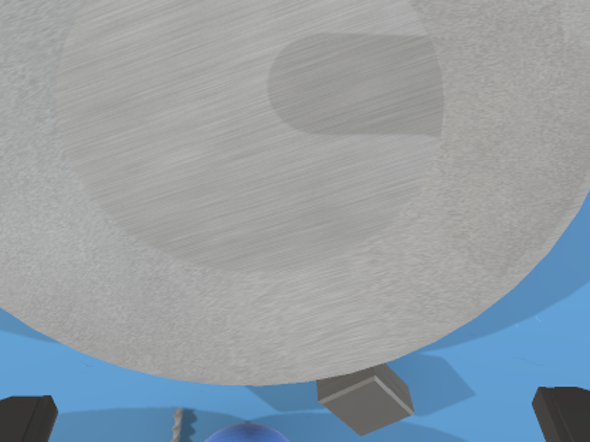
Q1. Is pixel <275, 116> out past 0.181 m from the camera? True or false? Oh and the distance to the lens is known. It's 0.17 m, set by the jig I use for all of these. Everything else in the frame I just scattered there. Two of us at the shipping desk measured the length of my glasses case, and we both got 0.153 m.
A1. False

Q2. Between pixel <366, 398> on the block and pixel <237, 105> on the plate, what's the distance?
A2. About 0.136 m

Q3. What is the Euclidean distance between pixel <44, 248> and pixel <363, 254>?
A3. About 0.106 m

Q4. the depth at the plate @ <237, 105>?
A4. About 0.167 m

